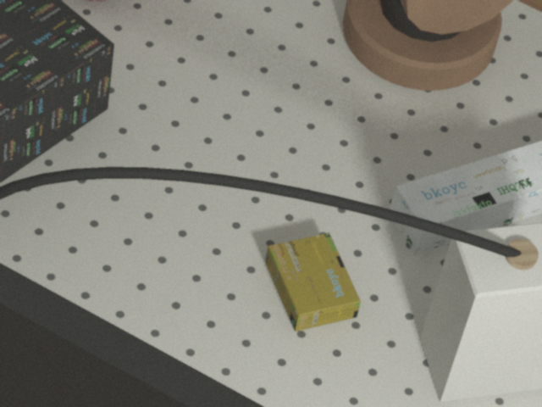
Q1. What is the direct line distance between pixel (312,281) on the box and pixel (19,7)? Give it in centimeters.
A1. 33

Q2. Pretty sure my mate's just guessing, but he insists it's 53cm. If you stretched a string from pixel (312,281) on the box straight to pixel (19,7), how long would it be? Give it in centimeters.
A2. 33

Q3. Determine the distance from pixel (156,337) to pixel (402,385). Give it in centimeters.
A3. 19

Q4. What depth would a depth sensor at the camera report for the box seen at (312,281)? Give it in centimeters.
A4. 172

